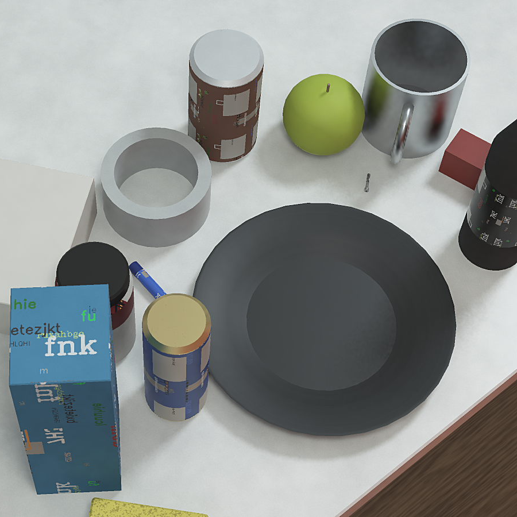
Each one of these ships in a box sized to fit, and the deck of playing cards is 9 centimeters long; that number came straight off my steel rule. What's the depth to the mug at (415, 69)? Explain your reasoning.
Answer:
Physical size: about 13.0 cm
Opposite edges: (390, 155), (432, 21)
Size in the image = sqrt((432 - 390)^2 + (155 - 21)^2) = 140 px
Focal length: about 1280 px
Depth = focal length * physical size / size in the image = 1280 * 13.0 / 140 = 118.9 cm
